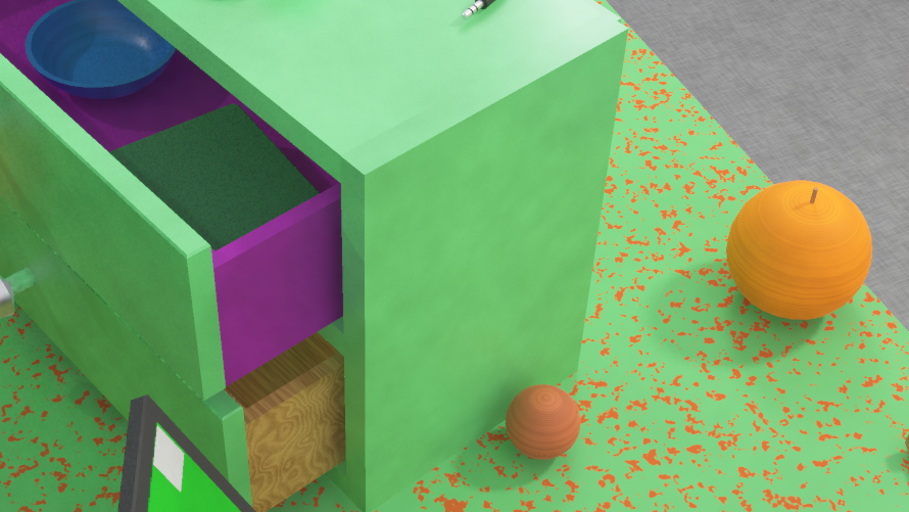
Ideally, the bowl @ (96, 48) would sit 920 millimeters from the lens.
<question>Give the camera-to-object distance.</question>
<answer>~858 millimeters.</answer>
